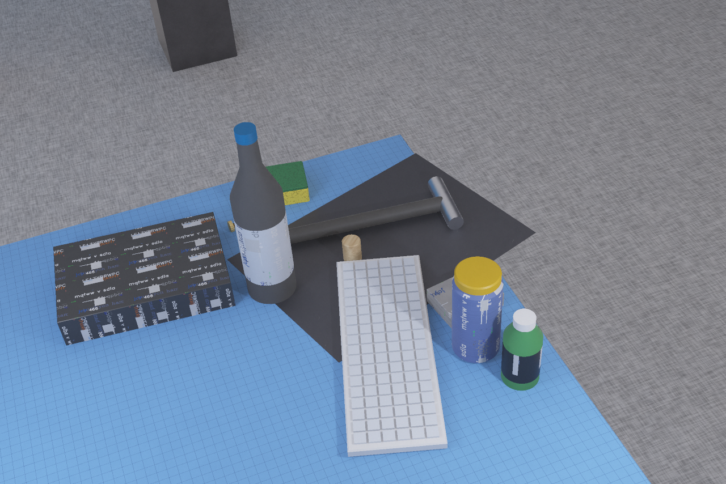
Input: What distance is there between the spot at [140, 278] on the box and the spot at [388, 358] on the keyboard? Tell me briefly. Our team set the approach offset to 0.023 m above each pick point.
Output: roughly 0.4 m
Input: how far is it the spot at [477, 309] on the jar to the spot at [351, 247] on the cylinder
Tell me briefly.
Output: Approximately 0.29 m.
